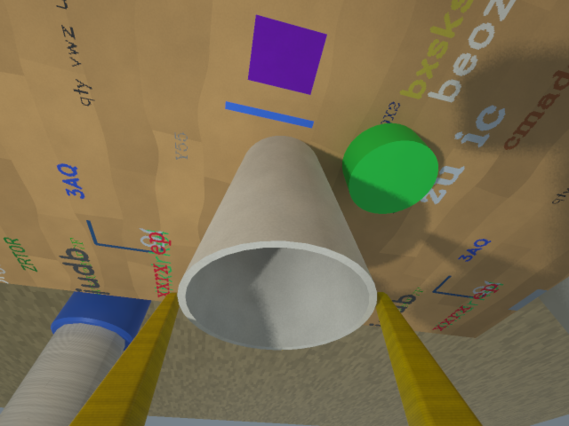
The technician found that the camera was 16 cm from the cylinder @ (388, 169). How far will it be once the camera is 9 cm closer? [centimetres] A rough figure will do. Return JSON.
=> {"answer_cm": 7}
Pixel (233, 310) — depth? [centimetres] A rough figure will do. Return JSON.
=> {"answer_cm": 14}
